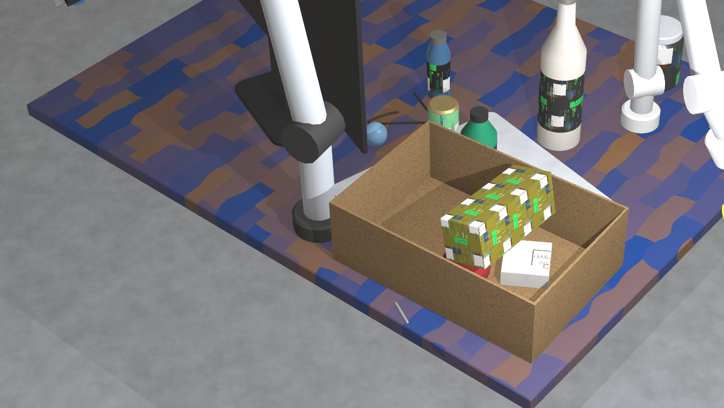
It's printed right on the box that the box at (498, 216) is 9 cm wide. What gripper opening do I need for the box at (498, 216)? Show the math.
Real span = 9.0 cm (your figure)
No estimate is needed, so the answer is 9.0 cm.
